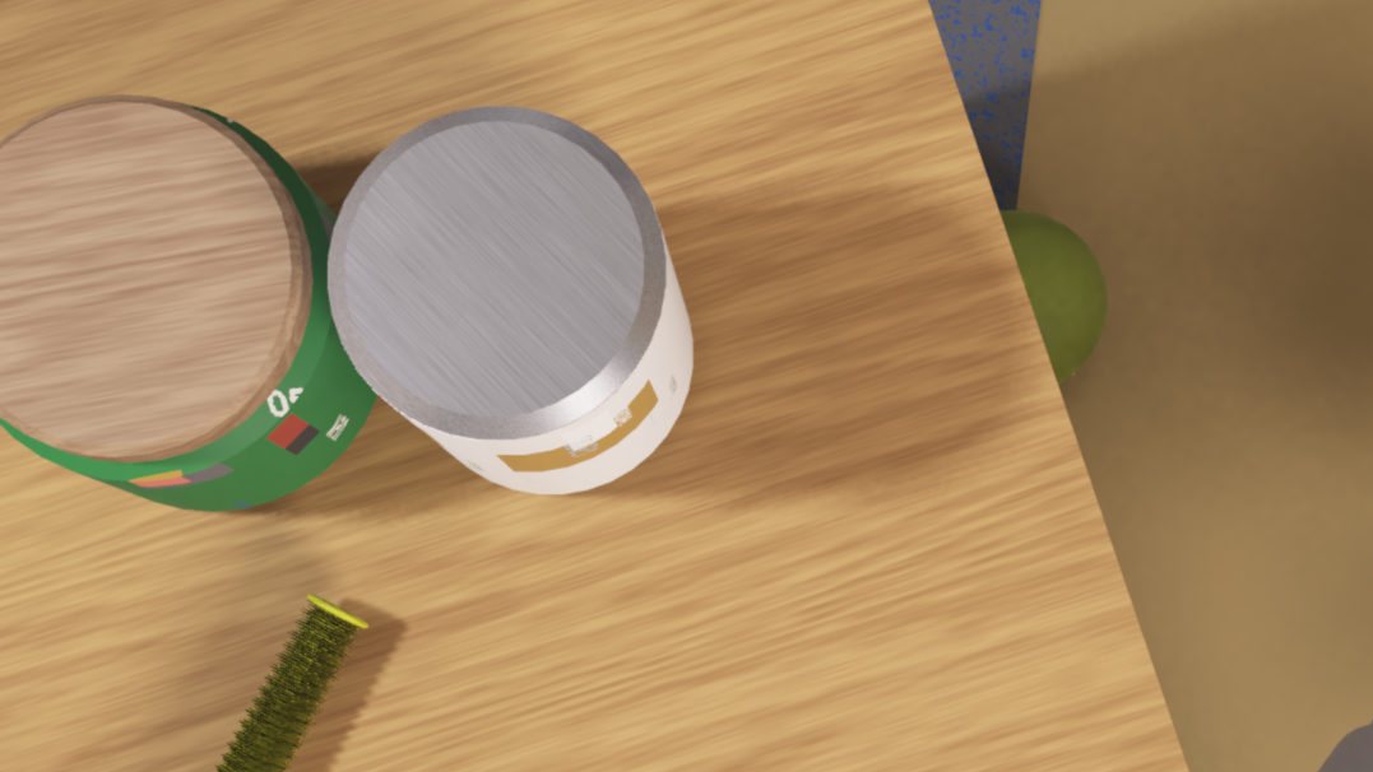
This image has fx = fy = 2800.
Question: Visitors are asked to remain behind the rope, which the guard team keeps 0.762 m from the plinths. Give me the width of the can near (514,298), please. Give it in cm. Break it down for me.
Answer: Depth ≈ 54.3 cm
Edge pixels: (415, 423), (628, 167)
Size in pixels = √((628 − 415)² + (423 − 167)²) = 333 px
True size = depth × size in pixels / focal length = 54.3 × 333 / 2800 = 6.5 cm
